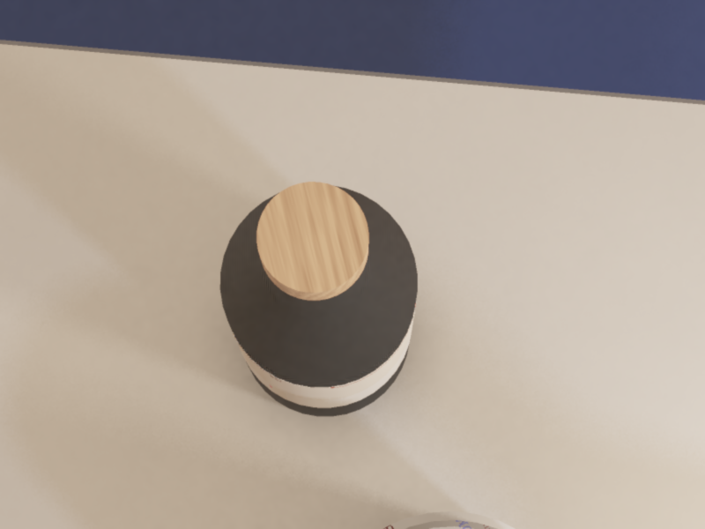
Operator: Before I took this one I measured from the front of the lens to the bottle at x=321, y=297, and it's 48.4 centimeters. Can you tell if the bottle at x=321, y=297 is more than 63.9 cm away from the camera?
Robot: no
